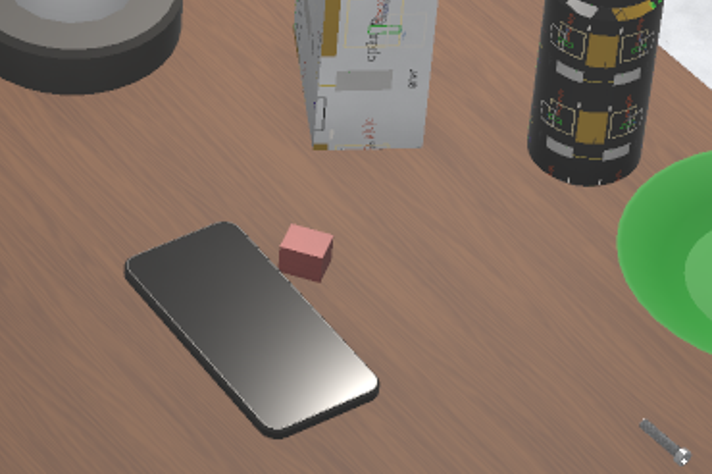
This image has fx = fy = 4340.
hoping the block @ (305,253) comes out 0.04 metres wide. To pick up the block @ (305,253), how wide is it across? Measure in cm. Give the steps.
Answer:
Depth ≈ 237.5 cm
Opposite edges: (282, 246), (330, 260)
Apparent size = √((330 - 282)² + (260 - 246)²) = 50 px
True size = depth × apparent size / focal length = 237.5 × 50 / 4340 = 2.7 cm
